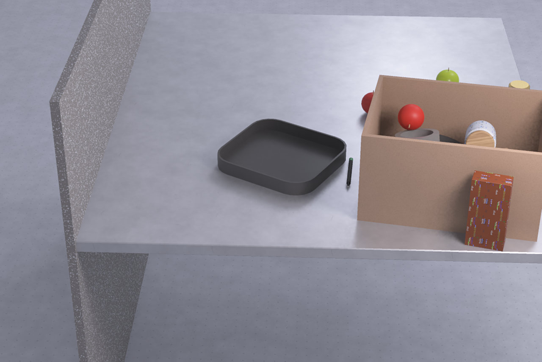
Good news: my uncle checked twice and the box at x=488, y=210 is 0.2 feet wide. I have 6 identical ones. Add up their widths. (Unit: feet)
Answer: 1.2 feet.
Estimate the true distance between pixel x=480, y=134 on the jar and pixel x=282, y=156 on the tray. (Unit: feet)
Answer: 1.3 feet.
